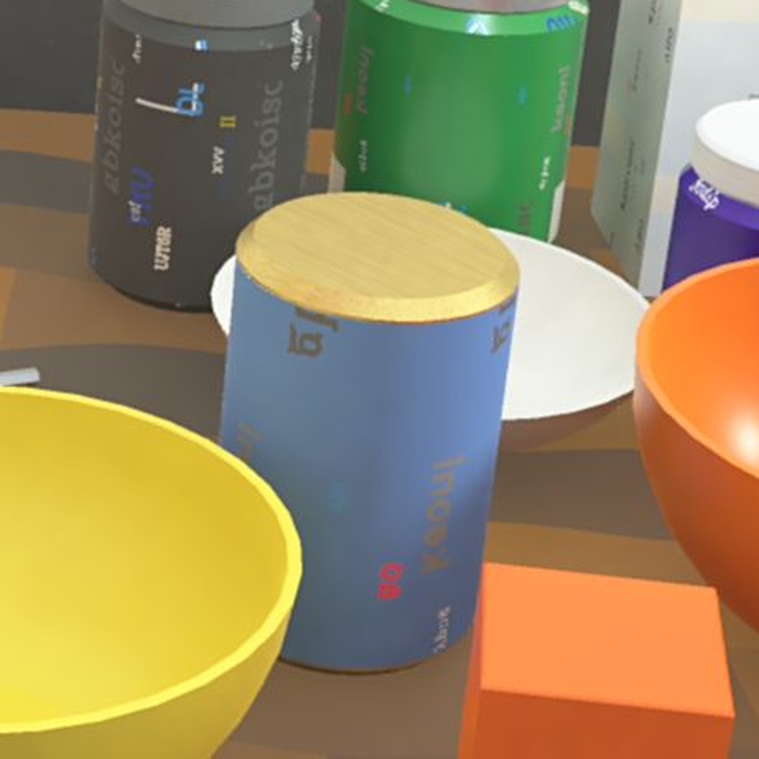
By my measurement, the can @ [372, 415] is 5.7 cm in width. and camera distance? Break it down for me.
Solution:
Real span ≈ 5.7 cm, as given
Edges: (220, 422), (496, 446)
Span in pixels = sqrt((496 - 220)^2 + (446 - 422)^2) = 277 px
Focal length ≈ 2490 px
Distance = focal length * real span / span in pixels = 2490 * 5.7 / 277 = 51.2 cm
